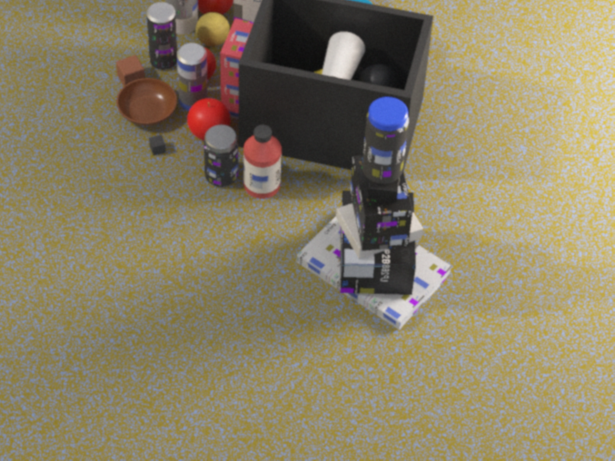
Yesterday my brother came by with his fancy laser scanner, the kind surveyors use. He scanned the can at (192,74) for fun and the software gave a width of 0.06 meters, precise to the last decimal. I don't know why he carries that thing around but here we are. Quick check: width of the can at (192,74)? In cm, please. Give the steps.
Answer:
Physical size ~ 6.0 cm, as given
So the width is 6.0 cm.
